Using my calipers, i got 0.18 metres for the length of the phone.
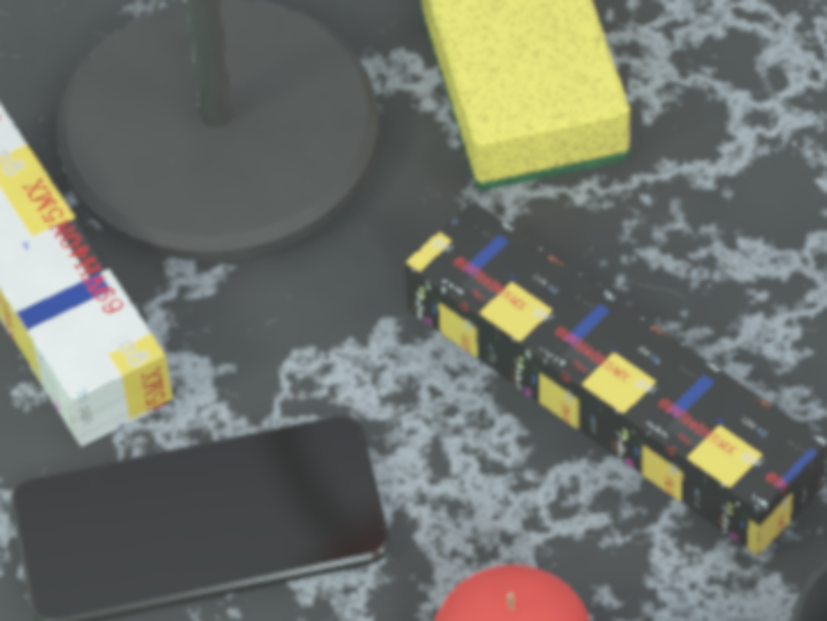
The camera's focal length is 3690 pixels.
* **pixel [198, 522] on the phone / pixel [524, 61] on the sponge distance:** 0.31 metres.
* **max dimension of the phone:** 0.18 metres.
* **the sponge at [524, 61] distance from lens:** 1.96 metres.
